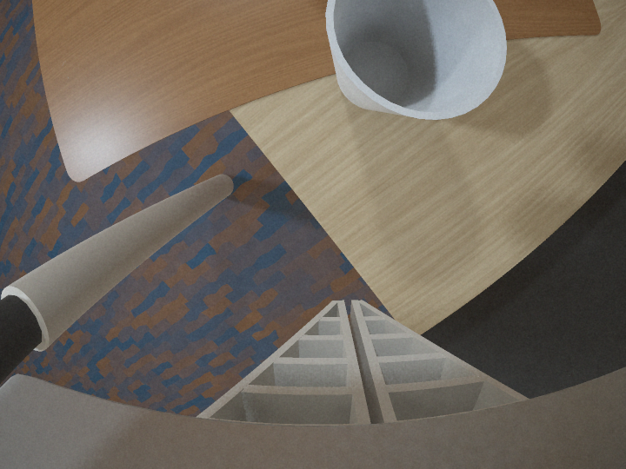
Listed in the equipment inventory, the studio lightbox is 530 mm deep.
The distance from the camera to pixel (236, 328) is 1378 mm.
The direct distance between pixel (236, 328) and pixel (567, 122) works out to 1397 mm.
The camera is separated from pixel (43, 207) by 1204 mm.
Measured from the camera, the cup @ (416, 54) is 186 mm away.
